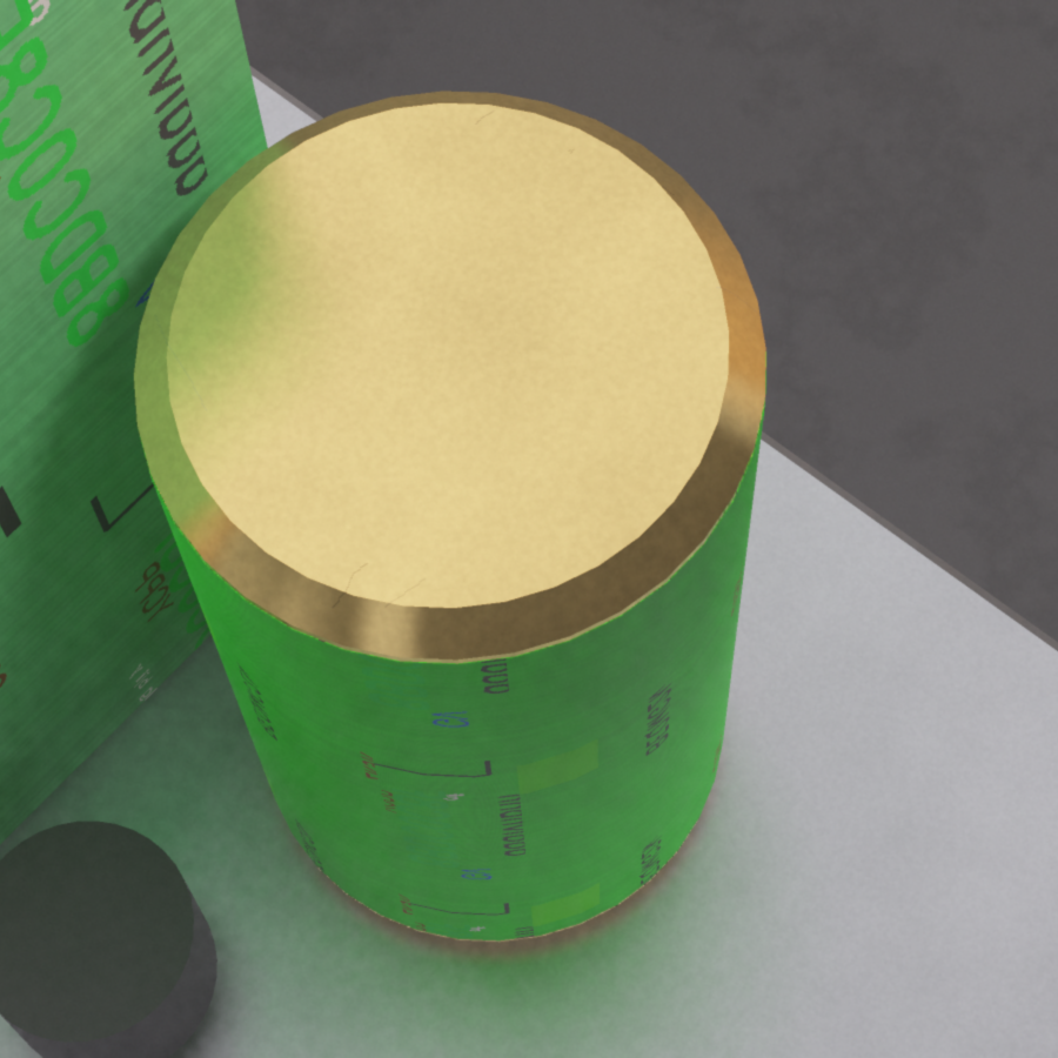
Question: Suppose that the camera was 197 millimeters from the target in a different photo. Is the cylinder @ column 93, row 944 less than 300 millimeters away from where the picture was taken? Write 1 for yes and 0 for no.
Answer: 0

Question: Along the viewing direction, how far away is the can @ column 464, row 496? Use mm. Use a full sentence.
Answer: The can @ column 464, row 496 sits 271 millimeters from the camera.

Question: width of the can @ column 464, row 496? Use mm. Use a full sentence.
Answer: In reality, the can @ column 464, row 496 is 66 millimeters wide.

